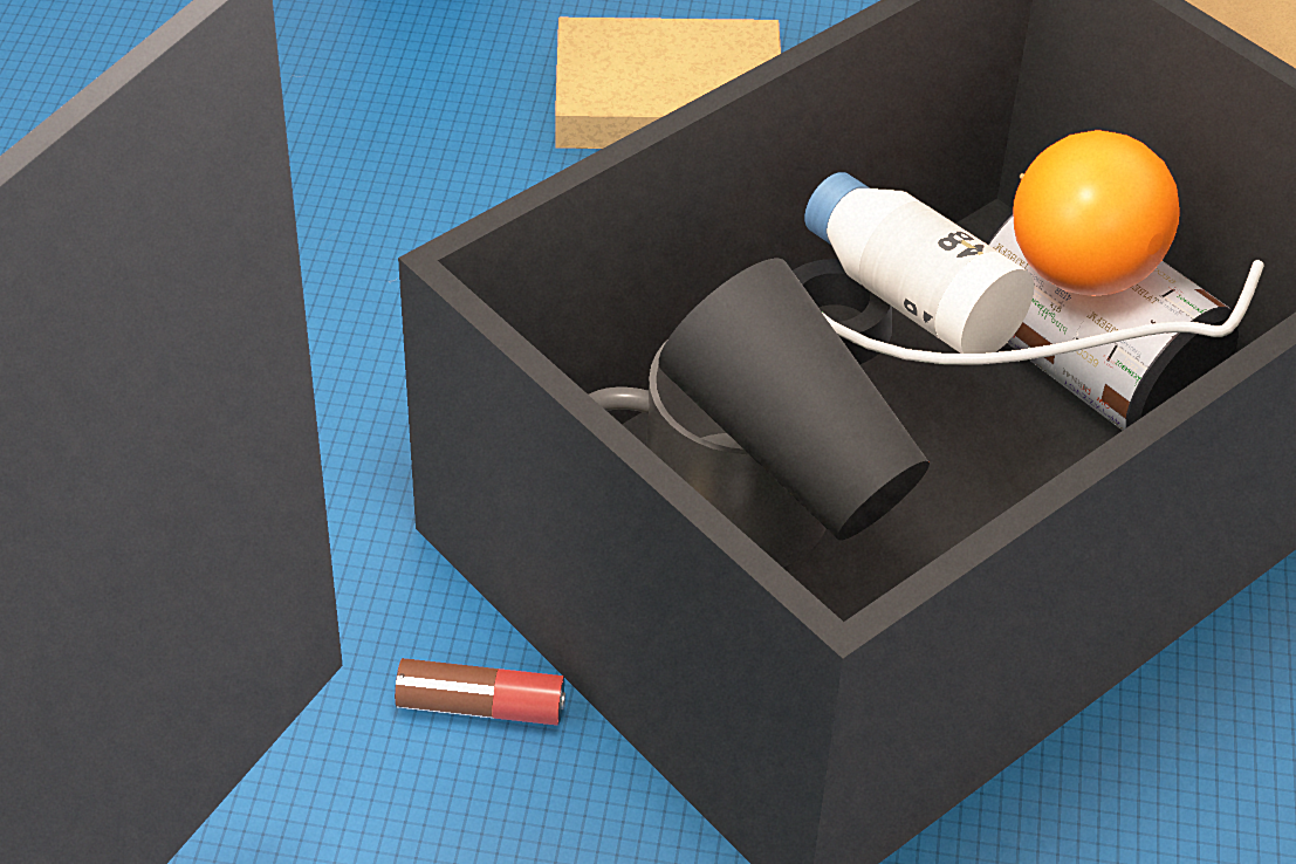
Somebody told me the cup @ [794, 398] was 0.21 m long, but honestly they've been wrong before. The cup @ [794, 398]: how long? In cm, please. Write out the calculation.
Depth ≈ 97.0 cm
Endpoints: (706, 298), (904, 497)
Size in the image = sqrt((904 - 706)^2 + (497 - 298)^2) = 281 px
Focal length ≈ 2380 px
True size = depth * size in the image / focal length = 97.0 * 281 / 2380 = 11.5 cm
